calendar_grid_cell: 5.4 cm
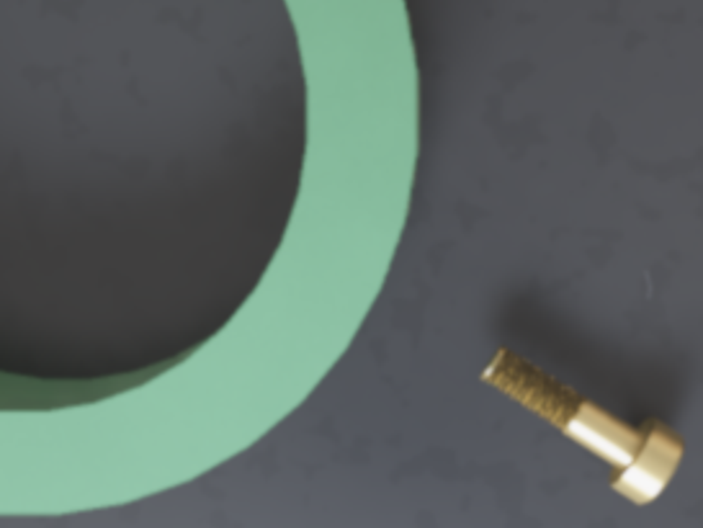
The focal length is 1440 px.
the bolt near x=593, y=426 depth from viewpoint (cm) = 19.7
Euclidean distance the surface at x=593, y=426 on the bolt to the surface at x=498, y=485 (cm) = 1.9
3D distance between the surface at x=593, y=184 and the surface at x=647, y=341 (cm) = 2.4
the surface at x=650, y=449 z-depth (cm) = 19.4
